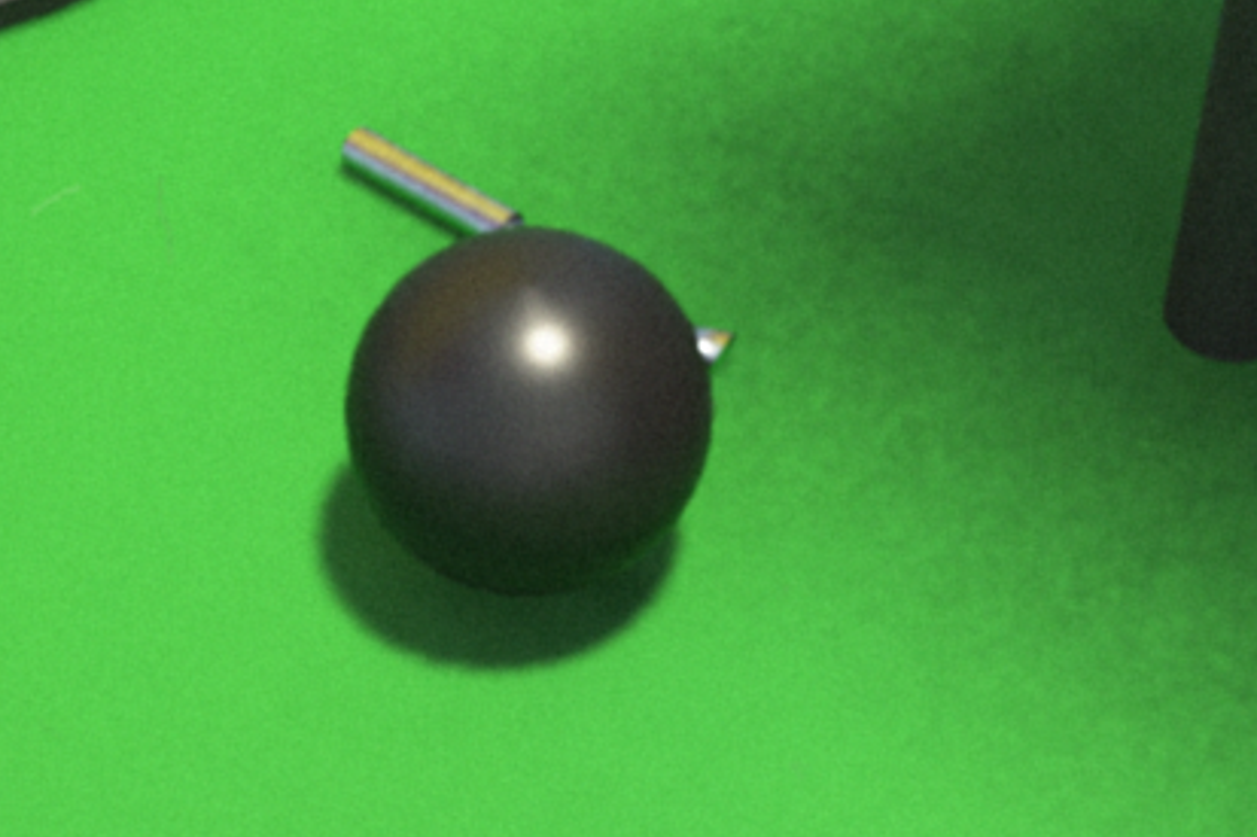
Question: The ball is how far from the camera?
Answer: 0.425 meters.

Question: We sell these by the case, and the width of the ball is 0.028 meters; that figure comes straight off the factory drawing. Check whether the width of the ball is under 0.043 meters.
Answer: Yes.

